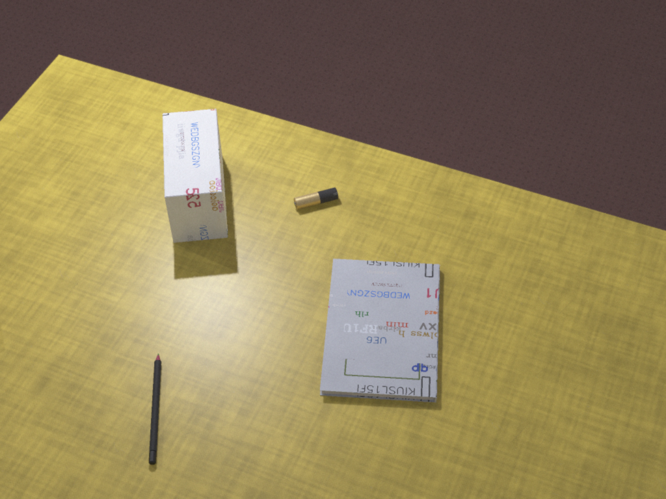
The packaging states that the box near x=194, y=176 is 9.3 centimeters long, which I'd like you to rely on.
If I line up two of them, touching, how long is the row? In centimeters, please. 18.6
